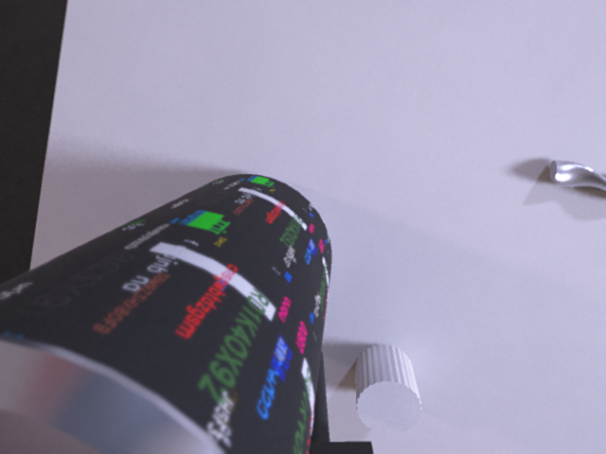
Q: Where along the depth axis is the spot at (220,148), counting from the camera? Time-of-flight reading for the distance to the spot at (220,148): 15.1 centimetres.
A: 15.1 centimetres
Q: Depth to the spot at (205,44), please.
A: 14.1 centimetres
